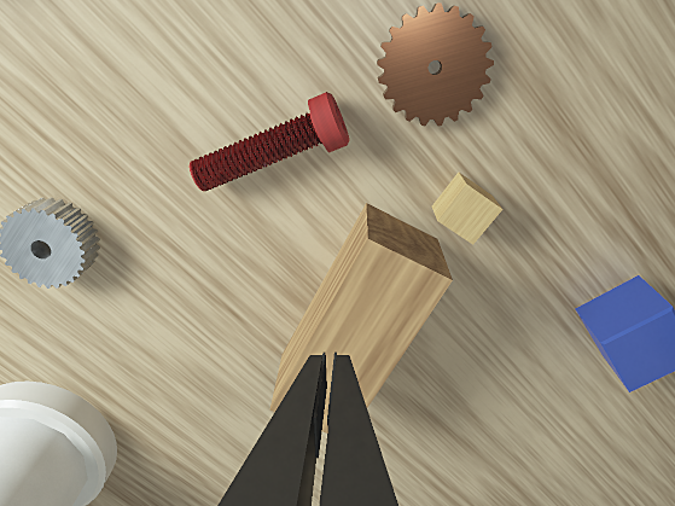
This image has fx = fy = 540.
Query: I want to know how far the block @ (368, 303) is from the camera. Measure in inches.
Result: 9.4
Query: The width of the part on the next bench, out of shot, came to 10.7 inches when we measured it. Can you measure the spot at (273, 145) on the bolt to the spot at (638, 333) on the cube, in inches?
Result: 7.6
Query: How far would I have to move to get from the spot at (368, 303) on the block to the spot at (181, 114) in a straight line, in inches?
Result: 4.9
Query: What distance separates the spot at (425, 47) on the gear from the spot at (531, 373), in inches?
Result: 7.4
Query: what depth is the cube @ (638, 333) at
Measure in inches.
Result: 10
